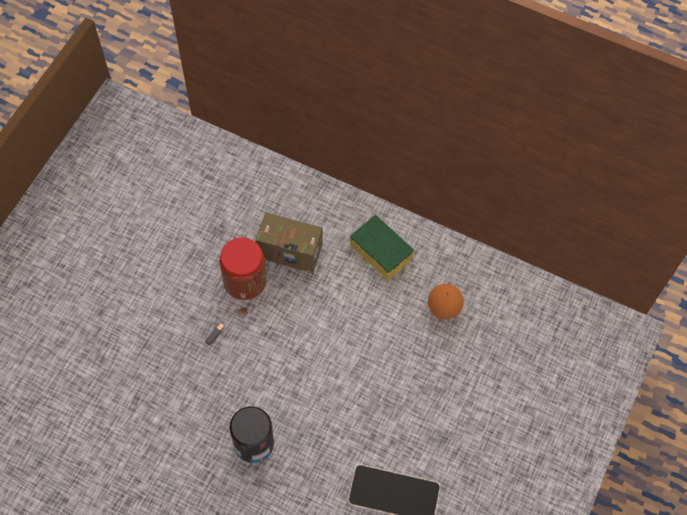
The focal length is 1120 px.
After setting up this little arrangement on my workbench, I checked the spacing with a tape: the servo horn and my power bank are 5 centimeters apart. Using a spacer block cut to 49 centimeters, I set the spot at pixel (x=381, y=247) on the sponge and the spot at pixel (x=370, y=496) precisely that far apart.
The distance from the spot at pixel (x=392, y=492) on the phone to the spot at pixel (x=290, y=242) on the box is 51 centimeters.
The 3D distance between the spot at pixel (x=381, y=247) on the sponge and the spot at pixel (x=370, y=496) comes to 49 centimeters.
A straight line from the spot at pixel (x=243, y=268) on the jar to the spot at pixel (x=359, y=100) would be 66 centimeters long.
